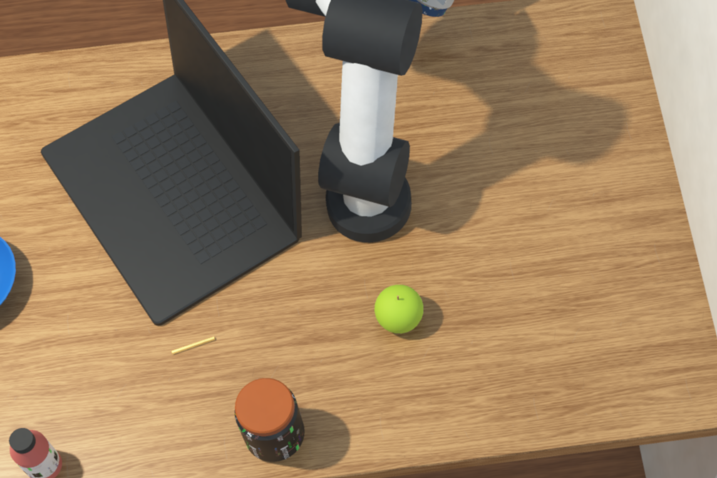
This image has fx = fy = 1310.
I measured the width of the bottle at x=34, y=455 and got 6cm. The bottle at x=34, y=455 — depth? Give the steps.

Physical span = 6.0 cm (from the question)
Edge pixels: (20, 468), (47, 441)
Apparent span = sqrt((47 - 20)**2 + (468 - 441)**2) = 38 px
Distance from the camera = focal length * physical span / apparent span = 1310 * 6.0 / 38 = 206.8 cm
